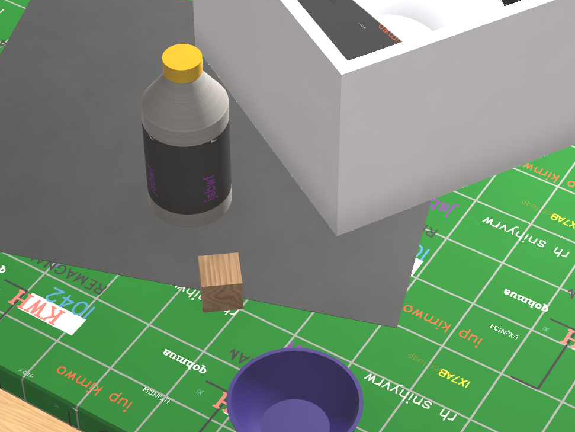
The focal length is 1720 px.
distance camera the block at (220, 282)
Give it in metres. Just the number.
1.29

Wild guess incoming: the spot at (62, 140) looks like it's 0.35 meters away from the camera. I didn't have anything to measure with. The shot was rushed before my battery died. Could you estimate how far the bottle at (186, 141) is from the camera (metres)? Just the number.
1.3

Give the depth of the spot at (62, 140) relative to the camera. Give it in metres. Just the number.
1.44

